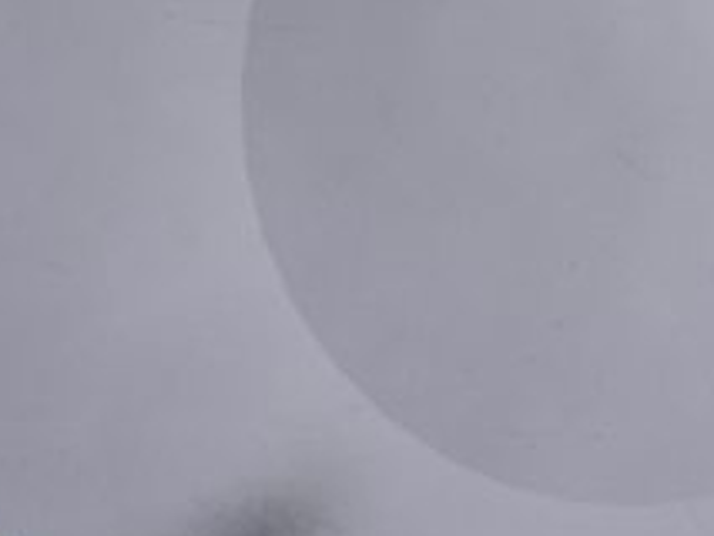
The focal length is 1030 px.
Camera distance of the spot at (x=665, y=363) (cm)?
18.6 cm
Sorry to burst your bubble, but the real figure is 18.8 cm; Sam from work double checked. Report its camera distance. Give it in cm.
18.8 cm
